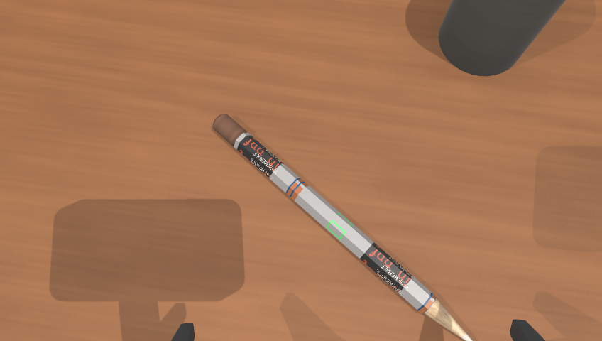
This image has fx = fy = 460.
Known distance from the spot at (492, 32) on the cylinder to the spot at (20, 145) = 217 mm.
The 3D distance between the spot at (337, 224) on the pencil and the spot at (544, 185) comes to 95 mm.
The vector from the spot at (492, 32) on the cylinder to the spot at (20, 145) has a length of 217 mm.
